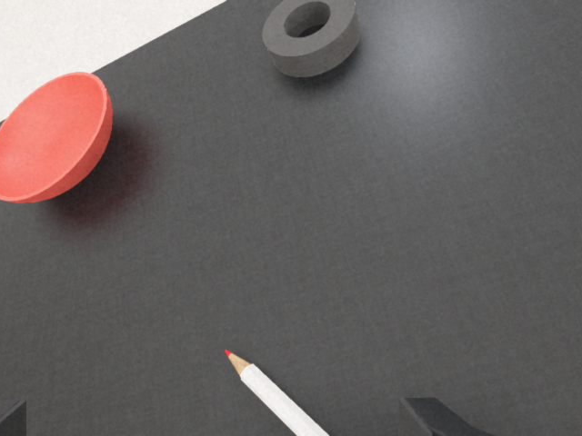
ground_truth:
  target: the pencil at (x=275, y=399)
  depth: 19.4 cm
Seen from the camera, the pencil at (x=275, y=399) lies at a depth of 19.4 cm.
